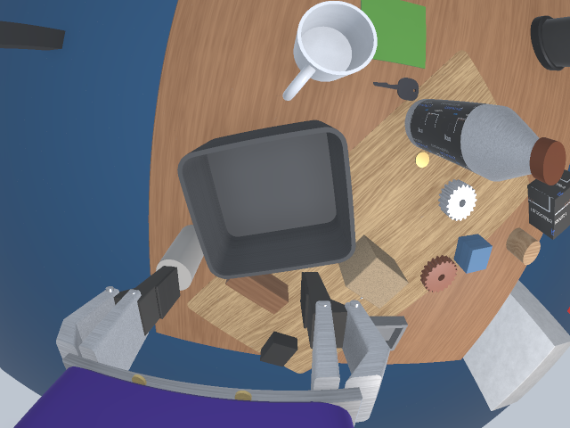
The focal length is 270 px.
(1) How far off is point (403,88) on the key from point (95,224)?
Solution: Straight-line distance, point (403,88) on the key to point (95,224): 151.5 cm.
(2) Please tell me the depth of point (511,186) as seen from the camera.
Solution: Along the camera's viewing axis, point (511,186) is 31.9 cm out.
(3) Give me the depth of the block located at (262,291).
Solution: In camera coordinates, the block located at (262,291) has a depth of 33.6 cm.
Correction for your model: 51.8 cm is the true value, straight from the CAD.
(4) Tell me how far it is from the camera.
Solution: The block located at (262,291) sits 51.8 cm from the camera.
